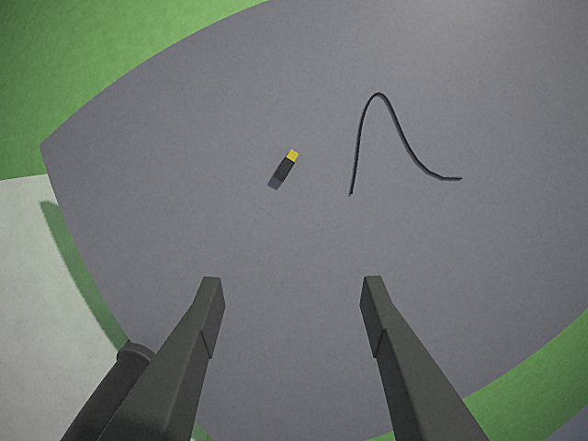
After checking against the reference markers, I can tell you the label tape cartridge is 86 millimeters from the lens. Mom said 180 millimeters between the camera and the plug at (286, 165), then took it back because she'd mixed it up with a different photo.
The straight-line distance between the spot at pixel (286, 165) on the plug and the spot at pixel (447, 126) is 228 millimeters.
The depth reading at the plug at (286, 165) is 341 millimeters.
